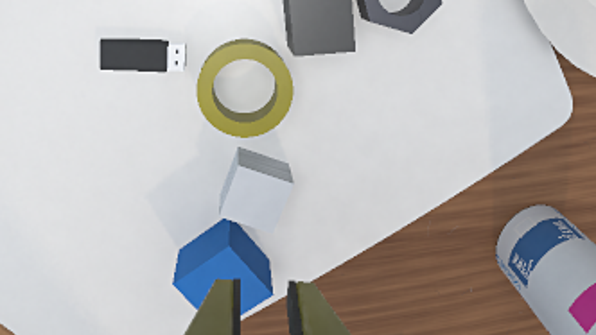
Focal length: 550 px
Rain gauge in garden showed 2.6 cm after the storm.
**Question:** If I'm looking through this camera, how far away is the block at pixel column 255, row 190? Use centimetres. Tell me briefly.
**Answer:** Maybe 27.3 cm.

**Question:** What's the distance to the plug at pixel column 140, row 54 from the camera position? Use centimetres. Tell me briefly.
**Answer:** 26.4 cm.

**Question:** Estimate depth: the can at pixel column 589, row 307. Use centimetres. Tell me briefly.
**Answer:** Roughly 23.6 cm from the viewpoint.

